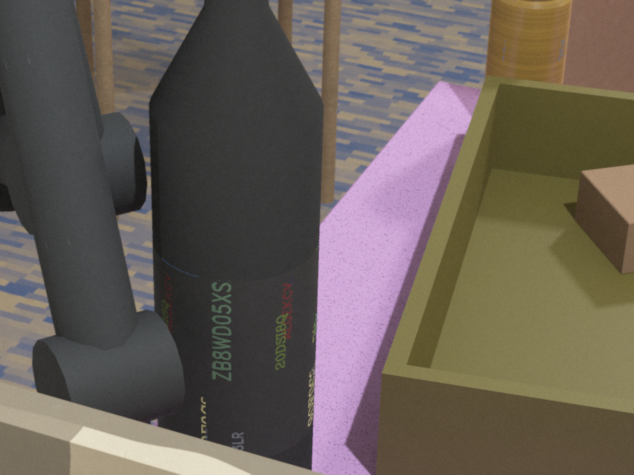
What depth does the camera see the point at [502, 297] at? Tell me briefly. Depth: 43.4 inches.
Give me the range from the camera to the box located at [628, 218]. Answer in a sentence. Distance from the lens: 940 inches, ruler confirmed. Roughly 43.9 inches. The 940 inches figure must have the wrong number or unit.
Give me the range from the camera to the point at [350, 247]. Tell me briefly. About 45.6 inches from the camera.
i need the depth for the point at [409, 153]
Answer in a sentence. I'd say 50.6 inches.
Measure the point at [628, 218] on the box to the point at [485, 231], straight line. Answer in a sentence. The distance is about 4.3 inches.
